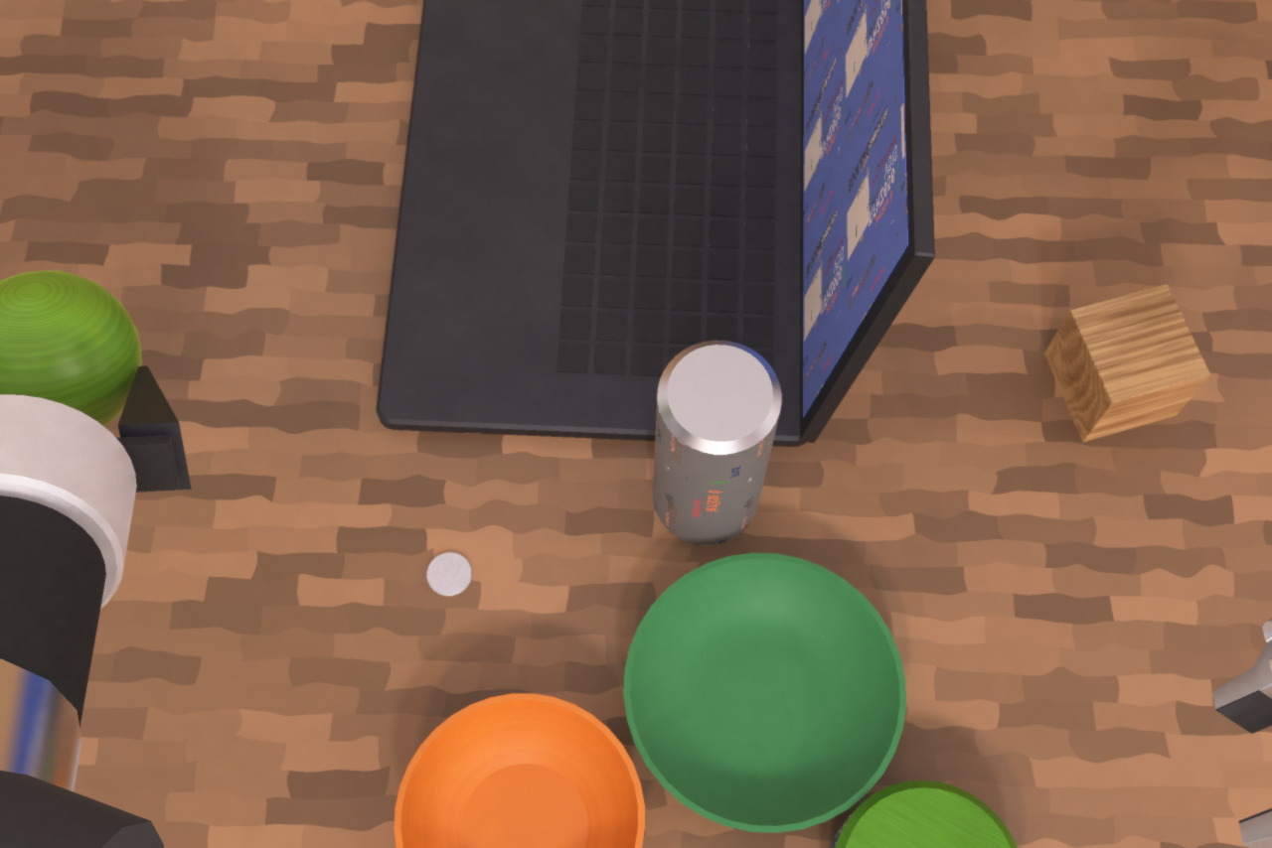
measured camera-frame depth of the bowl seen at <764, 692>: 73.8cm
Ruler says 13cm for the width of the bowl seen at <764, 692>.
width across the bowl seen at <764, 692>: 13cm
